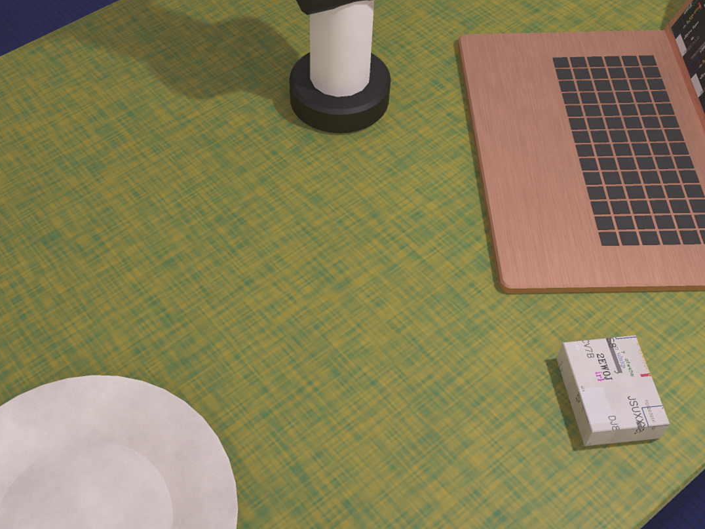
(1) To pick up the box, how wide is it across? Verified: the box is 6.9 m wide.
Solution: It looks closer to 6.9cm, so I'd double-check that 6.9 m.
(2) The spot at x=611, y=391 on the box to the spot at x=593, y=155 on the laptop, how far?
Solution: 28cm
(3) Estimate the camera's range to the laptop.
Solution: 91.4cm
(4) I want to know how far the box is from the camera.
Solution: 74cm
